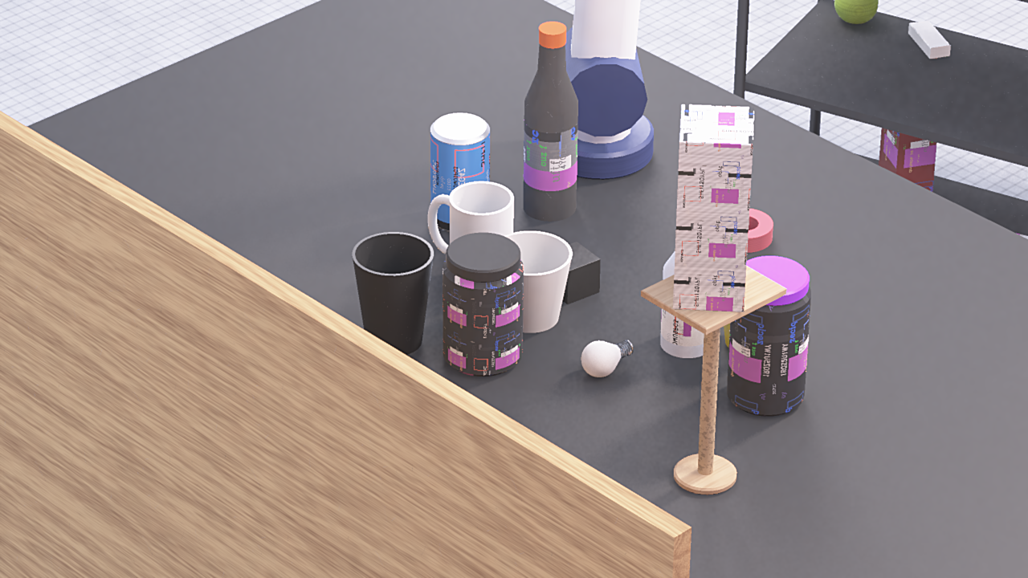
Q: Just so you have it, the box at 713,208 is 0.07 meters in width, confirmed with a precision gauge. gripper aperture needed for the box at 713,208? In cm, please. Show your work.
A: Real size = 7.0 cm (as stated)
There's nothing to calculate: the width is 7.0 cm.
